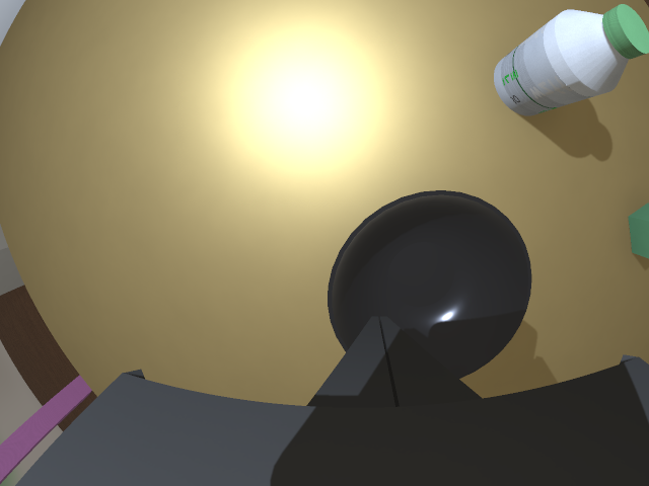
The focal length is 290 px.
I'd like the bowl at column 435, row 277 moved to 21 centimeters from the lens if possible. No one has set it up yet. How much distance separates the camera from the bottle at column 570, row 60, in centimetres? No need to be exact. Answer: 10
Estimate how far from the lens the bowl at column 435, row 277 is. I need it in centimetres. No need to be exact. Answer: 24
